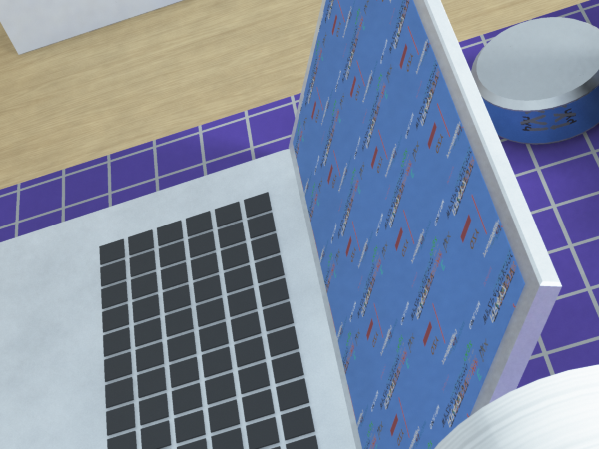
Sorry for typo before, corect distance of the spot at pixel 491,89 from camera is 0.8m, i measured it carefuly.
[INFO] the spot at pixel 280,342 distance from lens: 0.73m
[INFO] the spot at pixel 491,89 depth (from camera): 0.8m
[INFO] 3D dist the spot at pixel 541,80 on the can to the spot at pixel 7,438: 0.39m
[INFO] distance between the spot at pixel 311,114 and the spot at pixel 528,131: 0.14m
